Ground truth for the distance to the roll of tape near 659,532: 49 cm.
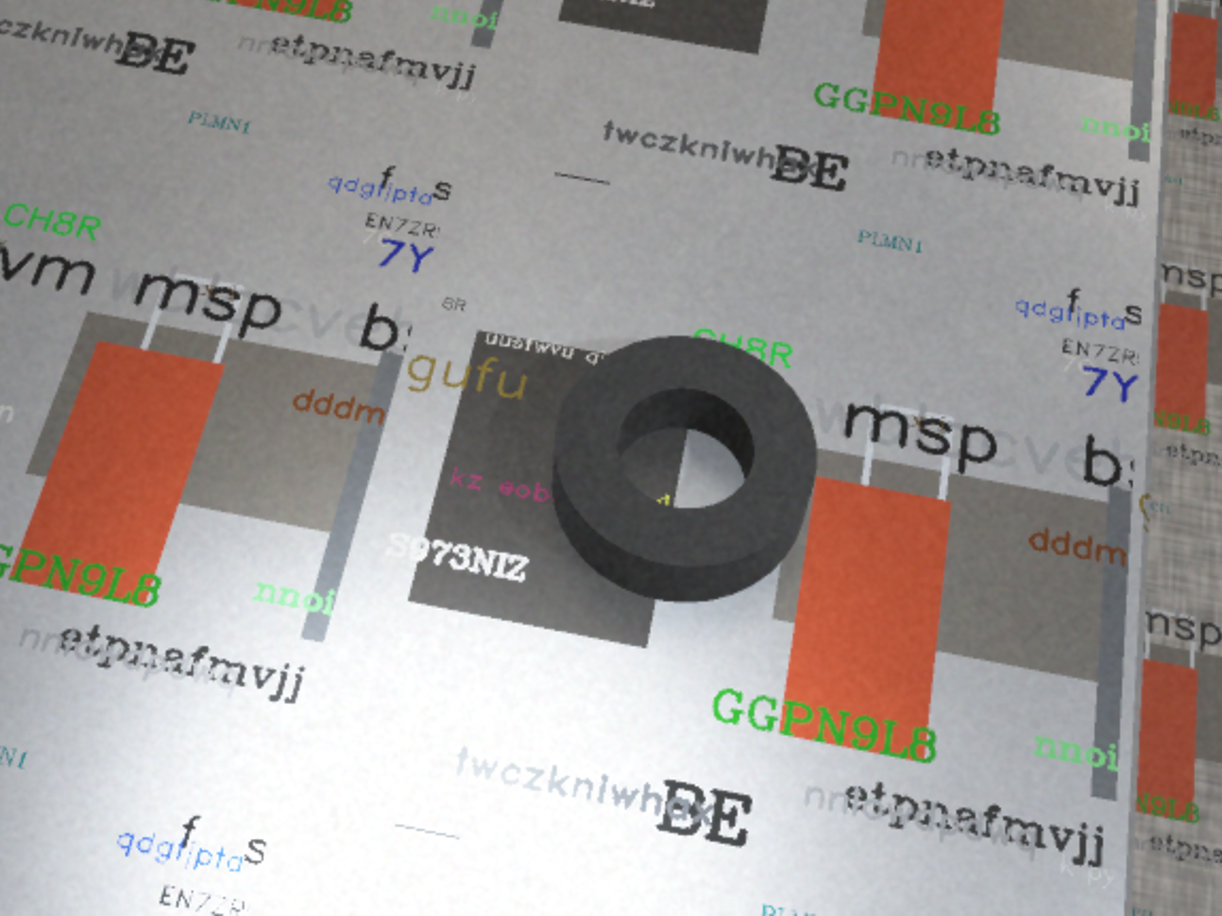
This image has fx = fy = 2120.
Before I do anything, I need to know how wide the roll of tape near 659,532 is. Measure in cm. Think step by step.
Distance = 49.0 cm (given)
Edges: (553, 469), (815, 469)
Apparent span = 815 - 553 = 262 px
Physical span = distance * apparent span / focal length = 49.0 * 262 / 2120 = 6.1 cm
